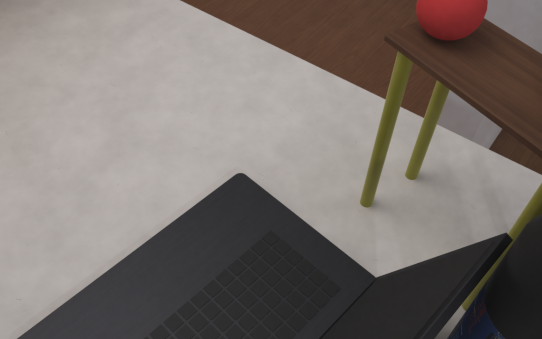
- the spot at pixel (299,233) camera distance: 0.655m.
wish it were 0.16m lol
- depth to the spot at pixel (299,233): 0.655m.
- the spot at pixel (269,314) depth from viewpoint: 0.586m.
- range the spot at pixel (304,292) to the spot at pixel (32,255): 0.33m.
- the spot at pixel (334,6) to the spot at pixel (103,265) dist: 1.987m.
